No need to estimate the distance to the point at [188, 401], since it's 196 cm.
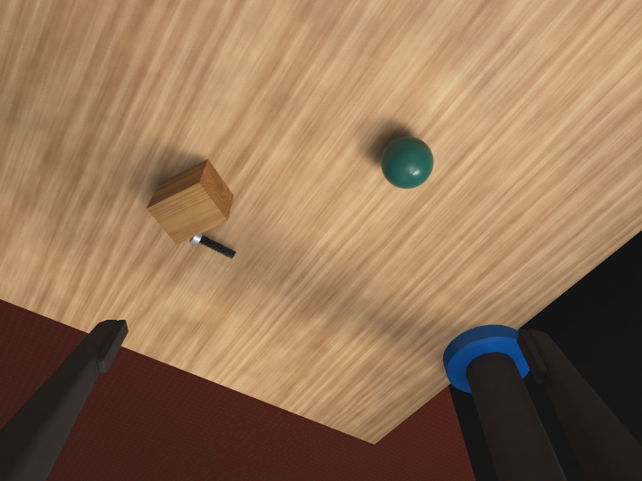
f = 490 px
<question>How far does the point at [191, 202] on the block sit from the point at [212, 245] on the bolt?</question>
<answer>About 7.3 cm</answer>
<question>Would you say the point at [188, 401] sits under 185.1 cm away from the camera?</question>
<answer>No</answer>
